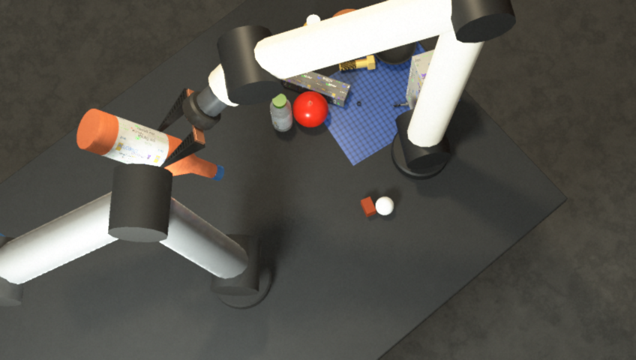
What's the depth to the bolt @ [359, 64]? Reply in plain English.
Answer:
It's about 2.37 m away.
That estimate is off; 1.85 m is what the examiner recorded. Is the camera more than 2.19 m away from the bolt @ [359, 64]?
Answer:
no
